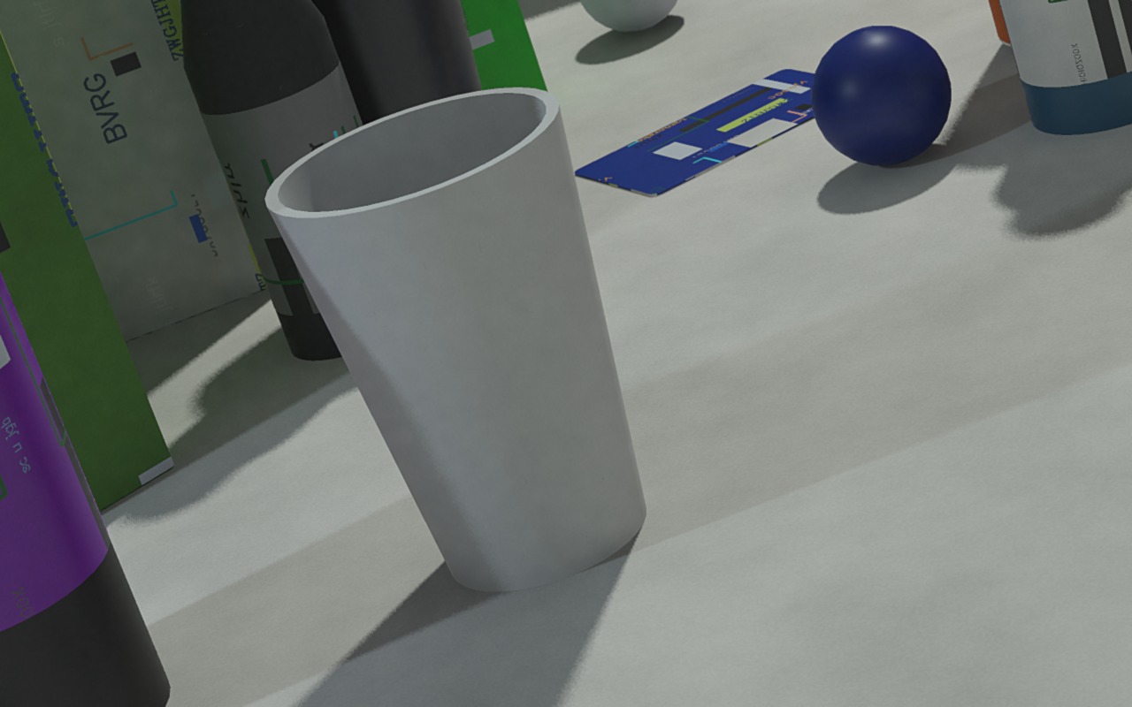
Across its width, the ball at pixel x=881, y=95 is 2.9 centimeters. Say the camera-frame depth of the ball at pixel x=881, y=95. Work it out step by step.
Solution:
Physical span ≈ 2.9 cm (as stated)
Edges: (811, 95), (951, 95)
Span in the image = 951 − 811 = 140 px
Focal length ≈ 2960 px
Distance = focal length × physical span / span in the image = 2960 × 2.9 / 140 = 61.3 cm
